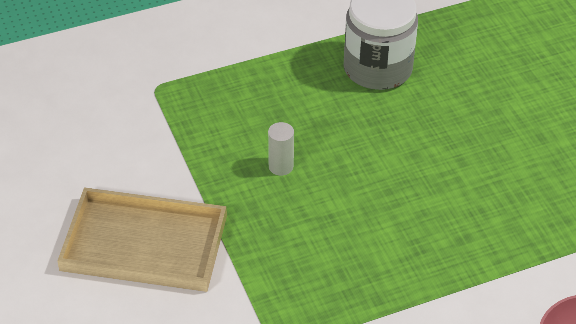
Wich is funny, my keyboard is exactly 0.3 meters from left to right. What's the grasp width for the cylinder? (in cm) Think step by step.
Depth ≈ 144.0 cm
Edges: (268, 148), (293, 148)
Size in the image = 293 − 268 = 25 px
Focal length ≈ 1270 px
True size = depth × size in the image ÷ focal length = 144.0 × 25 ÷ 1270 = 2.8 cm
